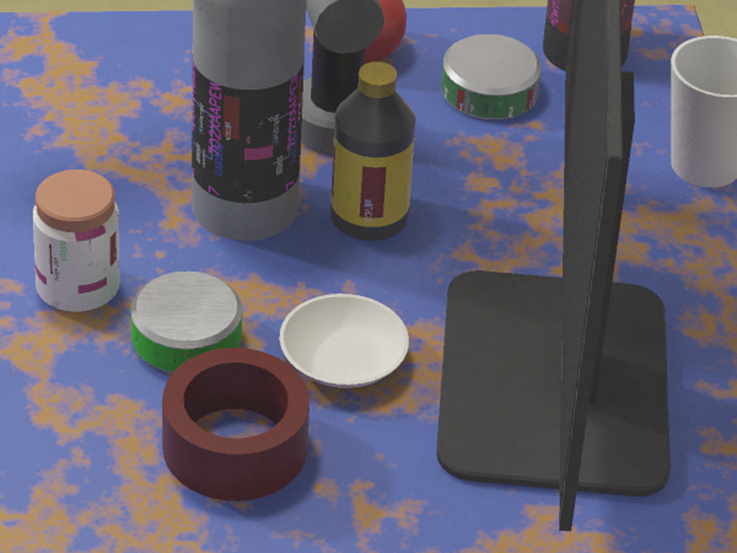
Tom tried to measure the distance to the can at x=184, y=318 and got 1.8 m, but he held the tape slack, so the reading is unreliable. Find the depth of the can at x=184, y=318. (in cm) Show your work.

Real size ≈ 8.6 cm
Edge pixels: (132, 338), (237, 297)
Size in pixels = sqrt((237 - 132)^2 + (338 - 297)^2) = 113 px
Focal length ≈ 2480 px
Distance from the camera = focal length * real size / size in pixels = 2480 * 8.6 / 113 = 188.7 cm
